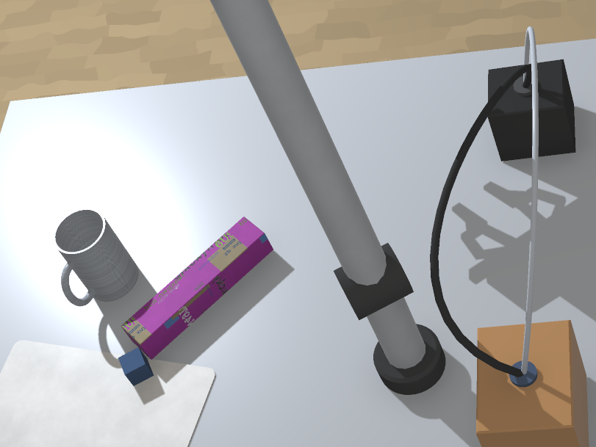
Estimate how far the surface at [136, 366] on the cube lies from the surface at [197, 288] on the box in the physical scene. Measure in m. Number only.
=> 0.12
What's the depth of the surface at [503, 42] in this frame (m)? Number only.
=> 2.81
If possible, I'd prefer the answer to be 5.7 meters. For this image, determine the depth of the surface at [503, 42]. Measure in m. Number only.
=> 2.81
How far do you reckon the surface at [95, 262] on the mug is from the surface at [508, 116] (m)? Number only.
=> 0.54
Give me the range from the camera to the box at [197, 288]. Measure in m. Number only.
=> 1.8
